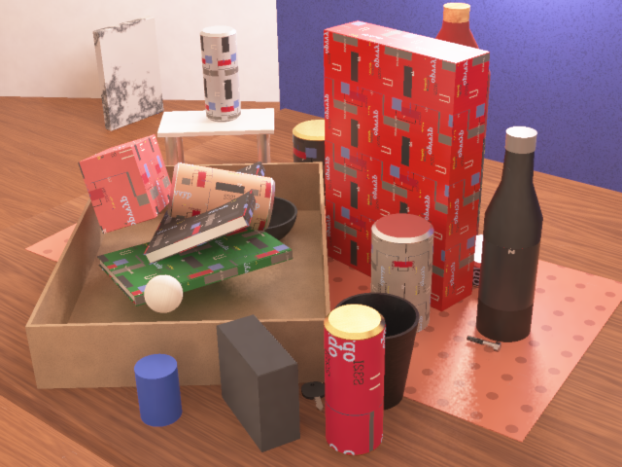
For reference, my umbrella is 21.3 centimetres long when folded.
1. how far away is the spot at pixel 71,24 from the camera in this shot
Approximately 401.7 centimetres
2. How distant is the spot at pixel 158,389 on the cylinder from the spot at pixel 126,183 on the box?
Approximately 27 centimetres
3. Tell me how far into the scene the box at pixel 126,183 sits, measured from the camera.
Approximately 99.9 centimetres
